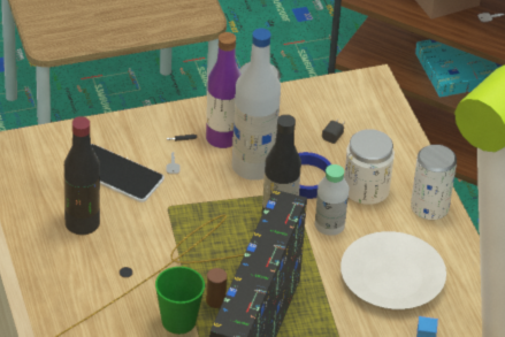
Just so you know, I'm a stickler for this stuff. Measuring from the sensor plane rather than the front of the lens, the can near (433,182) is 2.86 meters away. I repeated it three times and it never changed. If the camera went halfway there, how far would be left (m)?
1.43

